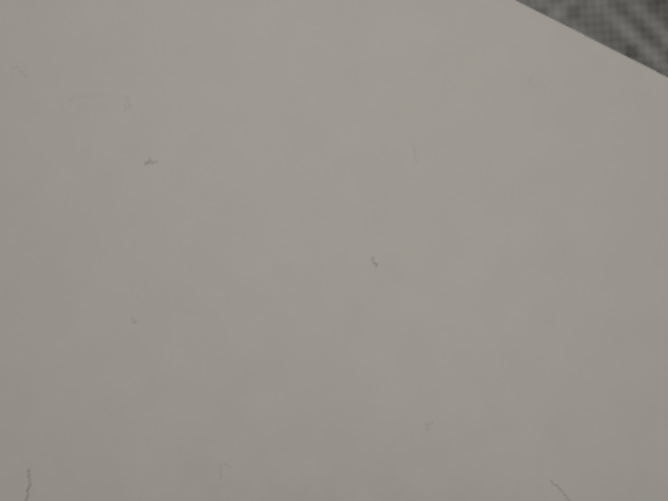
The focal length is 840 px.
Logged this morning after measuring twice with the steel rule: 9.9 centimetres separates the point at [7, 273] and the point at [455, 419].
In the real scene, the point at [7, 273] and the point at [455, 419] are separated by 9.9 centimetres, point to point.
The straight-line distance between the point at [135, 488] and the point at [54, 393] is 2.6 centimetres.
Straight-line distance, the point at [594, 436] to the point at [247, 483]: 7.9 centimetres.
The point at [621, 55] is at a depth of 18.3 centimetres.
